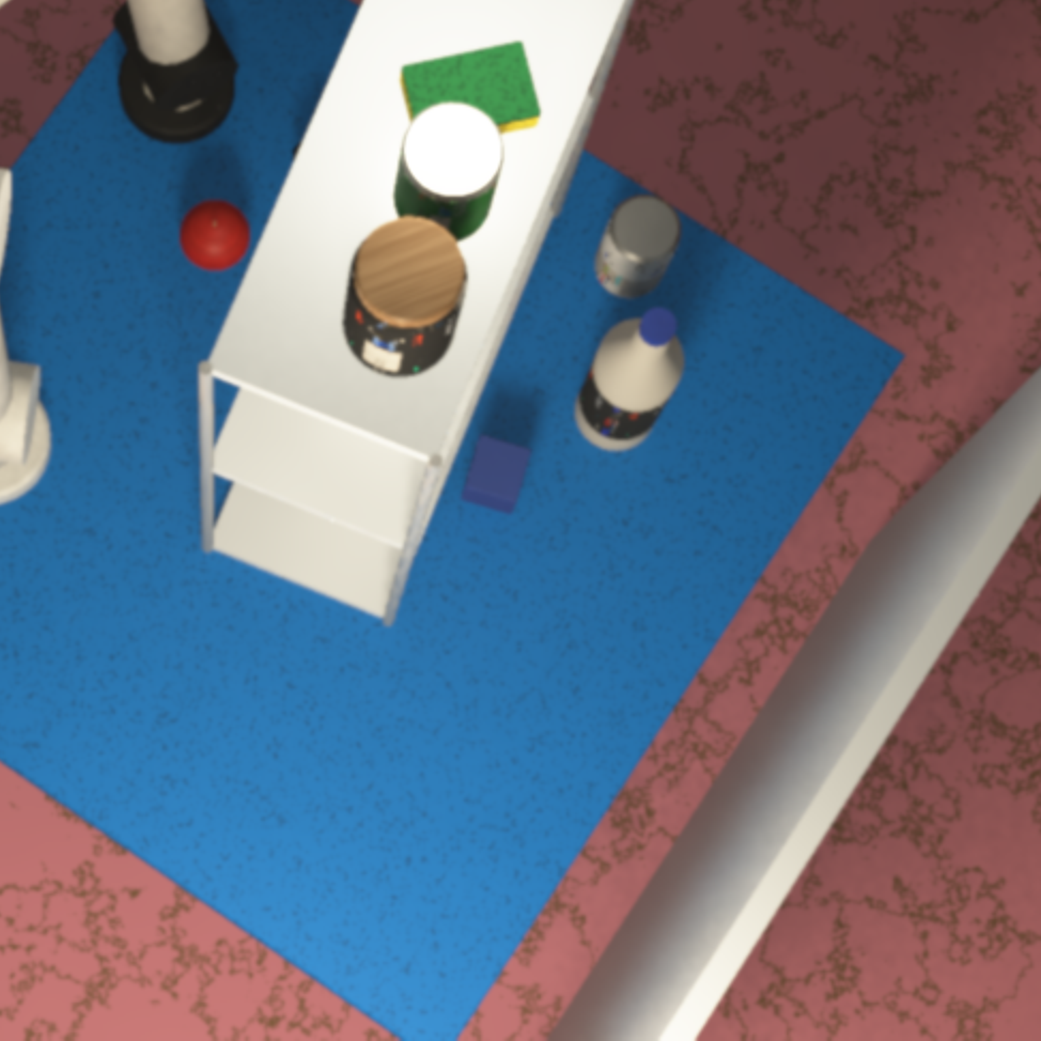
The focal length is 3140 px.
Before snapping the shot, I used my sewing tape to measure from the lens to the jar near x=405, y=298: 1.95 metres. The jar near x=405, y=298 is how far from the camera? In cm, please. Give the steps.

Distance ≈ 195.0 cm (your figure)
Answer: 195.0 cm
